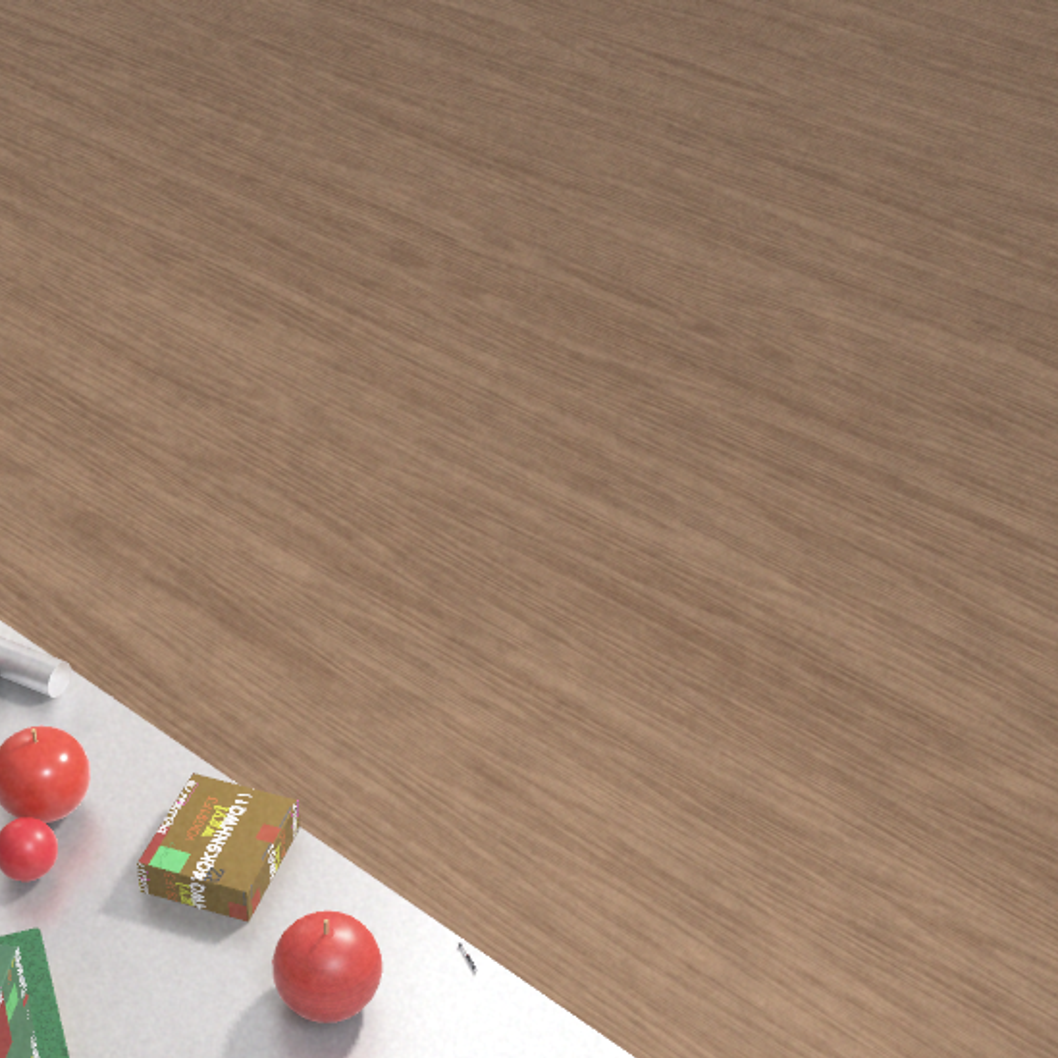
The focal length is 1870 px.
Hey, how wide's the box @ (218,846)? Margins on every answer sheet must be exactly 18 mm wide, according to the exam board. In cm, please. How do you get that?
Depth ≈ 117.1 cm
Opposite edges: (159, 829), (277, 862)
Apparent size = sqrt((277 - 159)^2 + (862 - 829)^2) = 123 px
Physical size = depth * apparent size / focal length = 117.1 * 123 / 1870 = 7.7 cm
